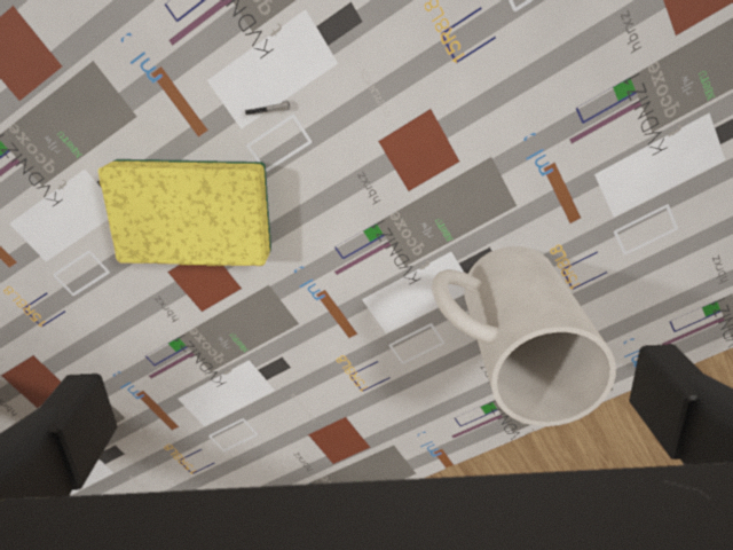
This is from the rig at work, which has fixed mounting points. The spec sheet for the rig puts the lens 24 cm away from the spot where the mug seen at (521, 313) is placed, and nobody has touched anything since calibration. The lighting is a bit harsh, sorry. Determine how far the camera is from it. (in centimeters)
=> 24
